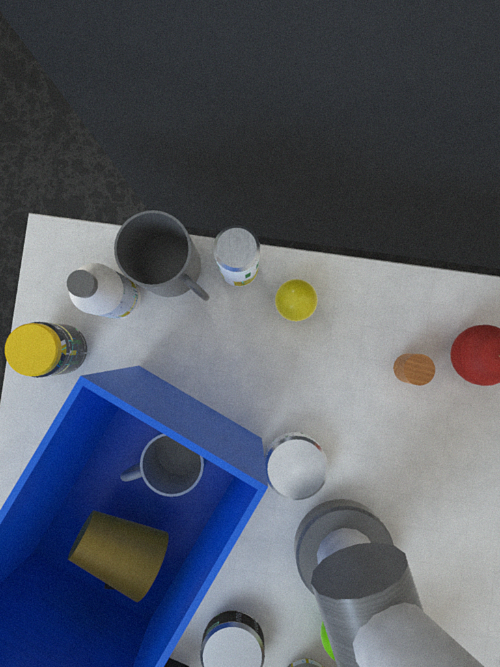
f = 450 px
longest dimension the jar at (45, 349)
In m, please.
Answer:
0.104
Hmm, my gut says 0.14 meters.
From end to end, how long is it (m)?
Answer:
0.104
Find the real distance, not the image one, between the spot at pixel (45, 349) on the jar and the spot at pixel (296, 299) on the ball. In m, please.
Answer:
0.312
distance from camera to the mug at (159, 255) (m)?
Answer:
0.635
